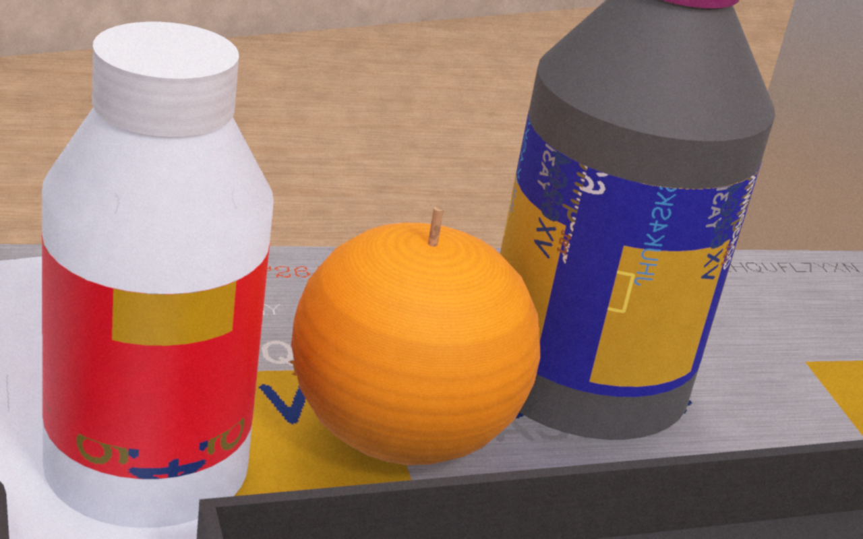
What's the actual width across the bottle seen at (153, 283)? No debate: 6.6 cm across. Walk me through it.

Physical size = 6.6 cm (from the question)
There's nothing to calculate: the width is 6.6 cm.
